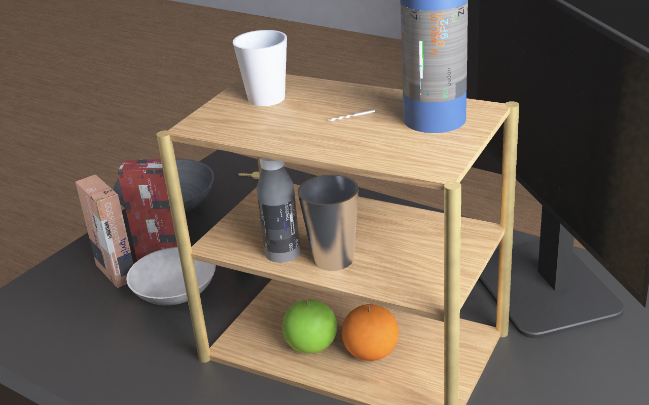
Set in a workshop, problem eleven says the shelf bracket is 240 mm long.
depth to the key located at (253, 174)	1731 mm
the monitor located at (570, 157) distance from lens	1179 mm
